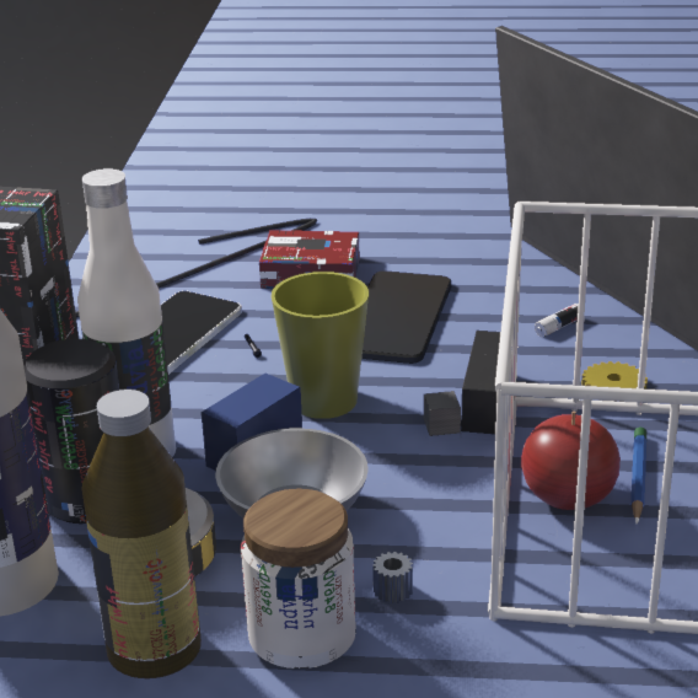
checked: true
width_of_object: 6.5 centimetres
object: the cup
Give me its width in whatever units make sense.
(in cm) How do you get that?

Real size = 6.5 cm (your figure)
So the width is 6.5 cm.
